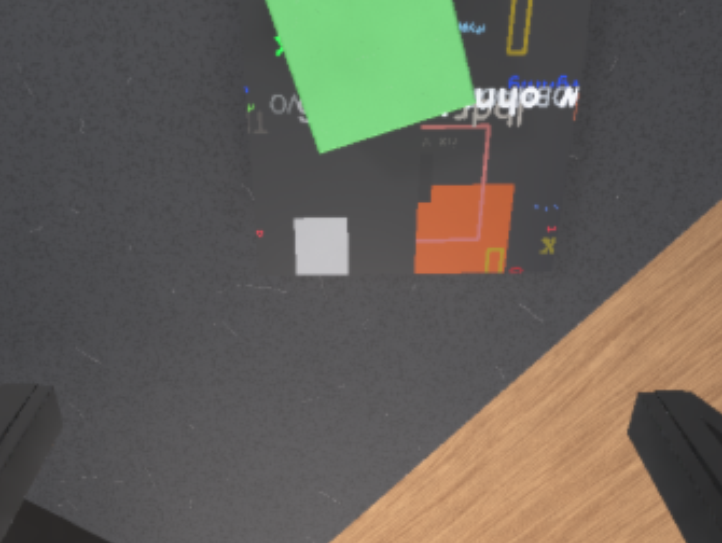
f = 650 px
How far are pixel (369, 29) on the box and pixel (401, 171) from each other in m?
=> 0.095 m
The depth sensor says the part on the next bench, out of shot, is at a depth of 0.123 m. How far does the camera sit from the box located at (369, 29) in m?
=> 0.209 m
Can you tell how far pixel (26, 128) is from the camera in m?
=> 0.309 m
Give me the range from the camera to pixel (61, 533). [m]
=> 0.573 m
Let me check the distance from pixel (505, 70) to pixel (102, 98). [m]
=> 0.186 m
